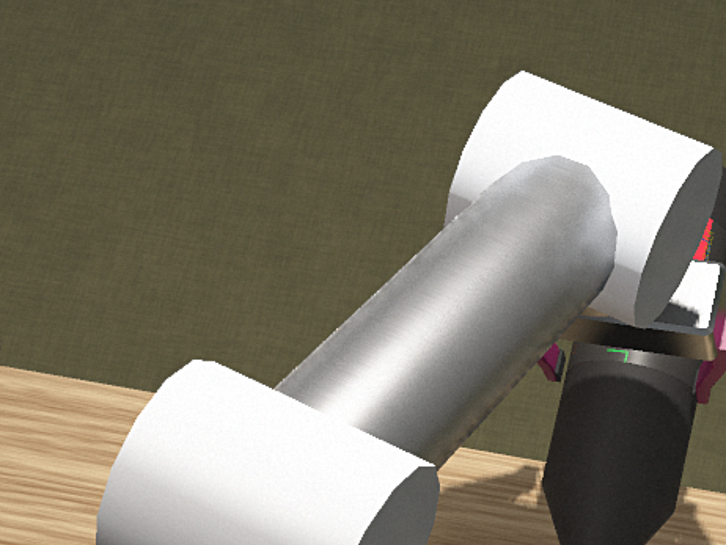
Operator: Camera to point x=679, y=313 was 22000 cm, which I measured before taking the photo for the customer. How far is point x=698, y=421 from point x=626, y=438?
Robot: about 105 cm
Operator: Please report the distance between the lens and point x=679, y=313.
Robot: 22000 cm can't be right. It looks like about 157.1 cm.
